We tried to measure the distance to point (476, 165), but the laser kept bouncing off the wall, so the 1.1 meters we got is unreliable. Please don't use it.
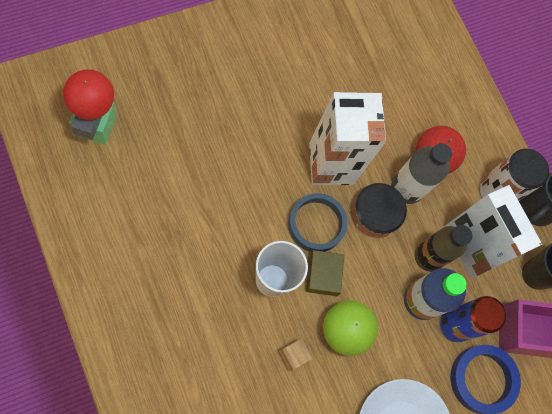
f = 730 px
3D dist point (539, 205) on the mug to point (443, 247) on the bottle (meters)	0.211
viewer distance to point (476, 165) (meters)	1.257
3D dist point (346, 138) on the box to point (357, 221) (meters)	0.201
